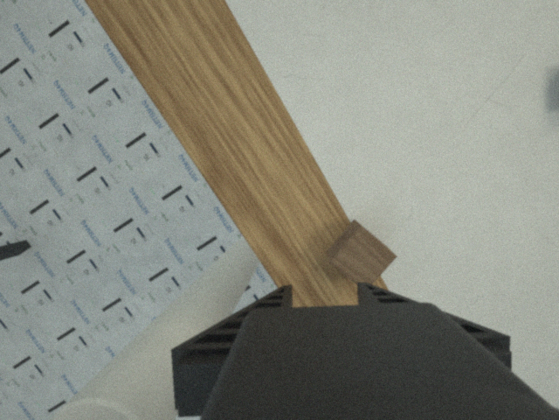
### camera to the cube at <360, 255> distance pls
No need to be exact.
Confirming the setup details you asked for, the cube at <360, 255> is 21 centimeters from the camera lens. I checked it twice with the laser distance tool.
According to the information above, 21 centimeters.

